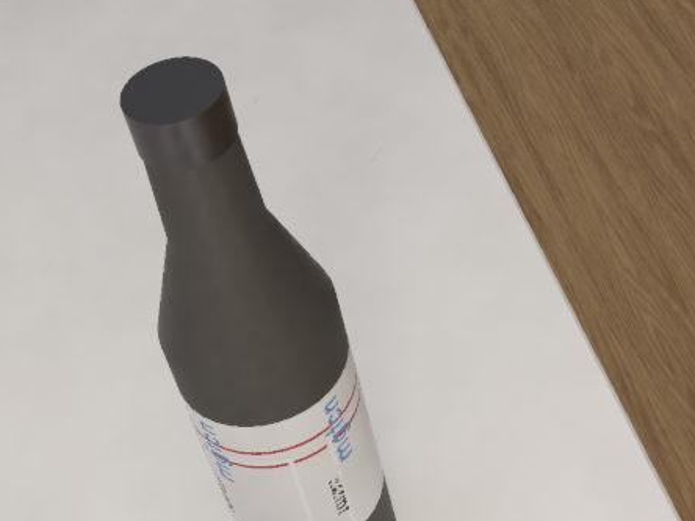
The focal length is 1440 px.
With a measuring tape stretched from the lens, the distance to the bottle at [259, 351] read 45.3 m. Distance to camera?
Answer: 45.3 m can't be right. It looks like about 45.3 cm.
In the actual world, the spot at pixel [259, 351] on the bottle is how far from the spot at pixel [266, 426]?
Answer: 3.3 cm.
